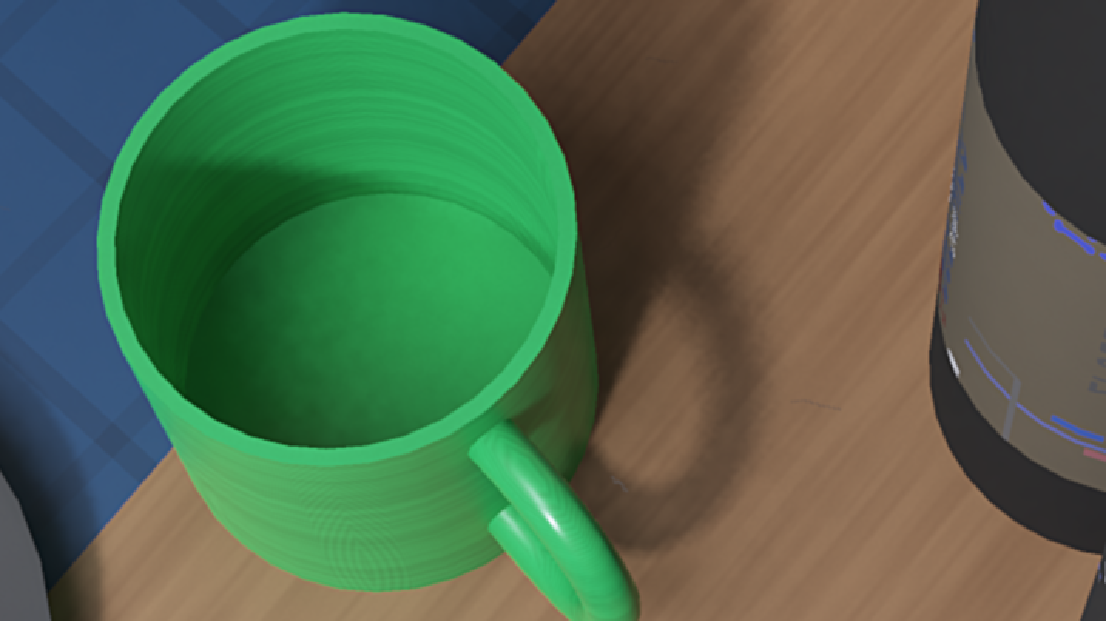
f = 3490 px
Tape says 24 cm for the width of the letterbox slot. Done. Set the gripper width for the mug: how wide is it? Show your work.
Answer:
Distance ≈ 60.3 cm
Endpoints: (139, 381), (588, 307)
Span in pixels = √((588 - 139)² + (381 - 307)²) = 455 px
True span = distance · span in pixels / focal length = 60.3 · 455 / 3490 = 7.9 cm
